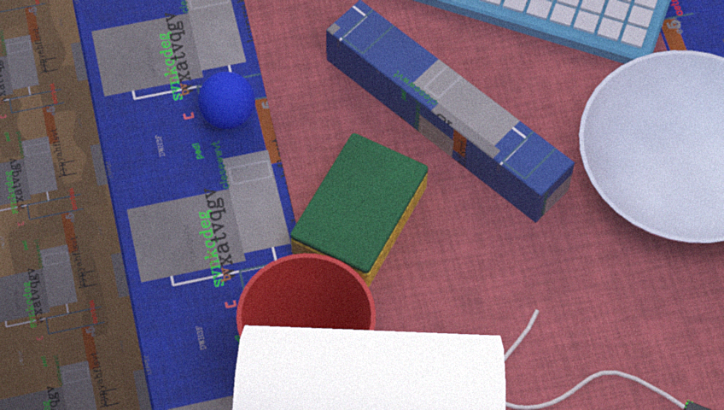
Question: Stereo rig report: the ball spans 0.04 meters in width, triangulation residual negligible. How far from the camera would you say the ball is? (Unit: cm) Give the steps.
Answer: True size = 4.0 cm (given)
Opposite edges: (198, 100), (254, 100)
Size in the image = 254 - 198 = 56 px
Focal length ~ 1750 px
Distance = focal length * true size / size in the image = 1750 * 4.0 / 56 = 125.0 cm
